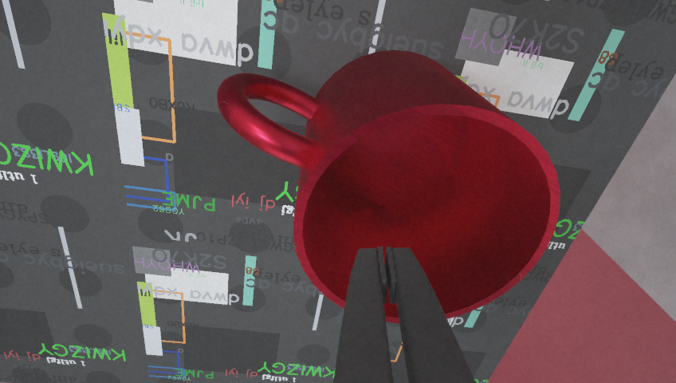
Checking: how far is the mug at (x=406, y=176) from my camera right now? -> Somewhere near 7.9 inches.
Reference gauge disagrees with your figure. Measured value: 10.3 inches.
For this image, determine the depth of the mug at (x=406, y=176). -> The stated value is 10.3 inches.
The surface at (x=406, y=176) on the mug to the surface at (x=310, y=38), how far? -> I get 4.4 inches.
